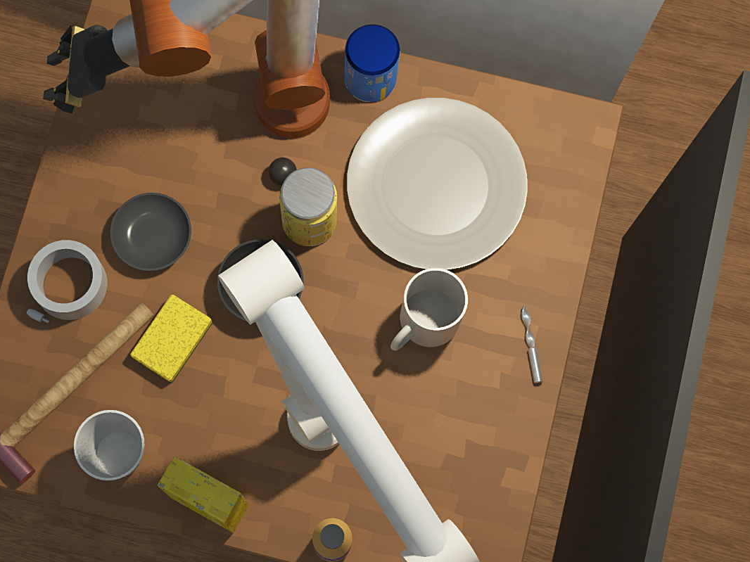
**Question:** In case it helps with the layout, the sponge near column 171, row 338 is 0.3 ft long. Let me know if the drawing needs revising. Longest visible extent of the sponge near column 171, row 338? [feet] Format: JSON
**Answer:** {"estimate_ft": 0.3}

